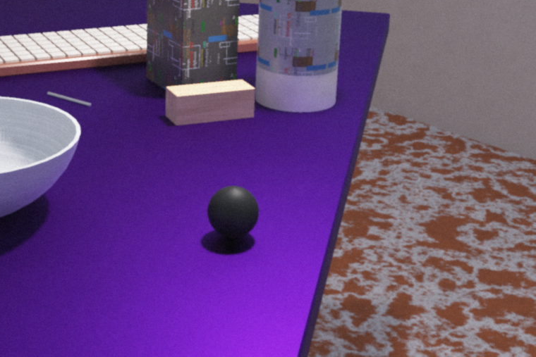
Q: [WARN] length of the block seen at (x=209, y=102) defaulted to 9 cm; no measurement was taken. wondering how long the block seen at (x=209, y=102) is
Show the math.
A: Distance from the camera ≈ 104.8 cm
Endpoints: (165, 106), (254, 98)
Span in the image = sqrt((254 - 165)^2 + (106 - 98)^2) = 89 px
Focal length ≈ 1020 px
Actual span = distance from the camera * span in the image / focal length = 104.8 * 89 / 1020 = 9.1 cm
